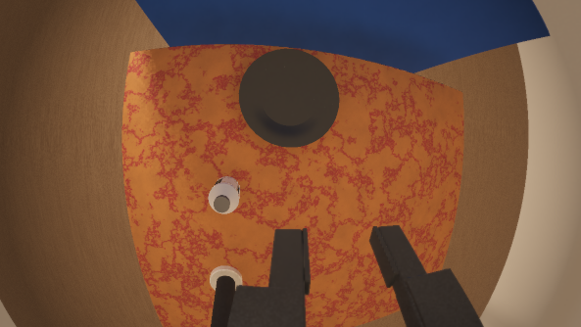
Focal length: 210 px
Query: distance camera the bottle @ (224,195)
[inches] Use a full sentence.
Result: The camera is separated from the bottle @ (224,195) by 14.8 inches.
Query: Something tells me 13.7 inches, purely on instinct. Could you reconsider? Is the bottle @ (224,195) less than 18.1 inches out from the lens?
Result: yes
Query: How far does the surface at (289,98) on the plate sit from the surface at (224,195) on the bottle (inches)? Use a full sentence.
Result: From the surface at (224,195) on the bottle to the surface at (289,98) on the plate it is 10.7 inches.
